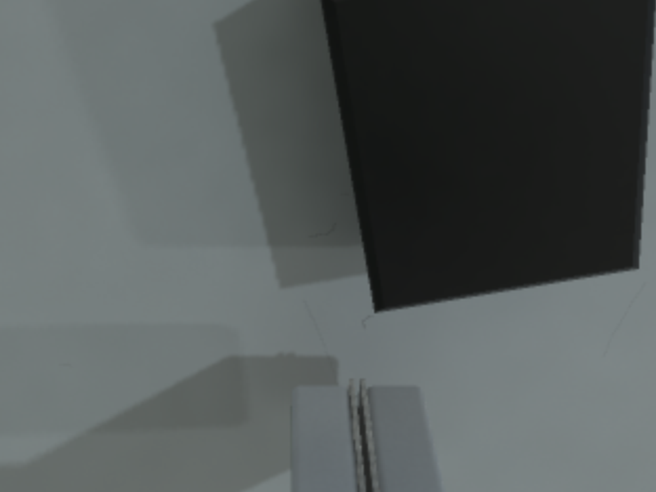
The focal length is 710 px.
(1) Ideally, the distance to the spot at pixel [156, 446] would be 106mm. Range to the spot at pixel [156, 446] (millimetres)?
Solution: Close to 136mm.
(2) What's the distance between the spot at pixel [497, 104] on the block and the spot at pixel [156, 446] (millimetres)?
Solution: It's about 92mm.
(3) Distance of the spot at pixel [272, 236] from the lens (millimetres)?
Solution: It's about 115mm away.
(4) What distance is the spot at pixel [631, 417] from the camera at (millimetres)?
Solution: Roughly 136mm from the viewpoint.
